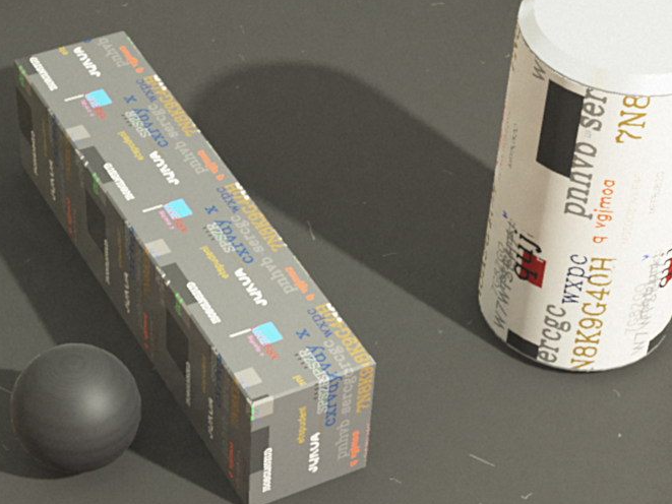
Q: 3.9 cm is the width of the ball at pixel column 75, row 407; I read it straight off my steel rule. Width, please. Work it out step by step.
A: Actual size = 3.9 cm (from the question)
So the width is 3.9 cm.
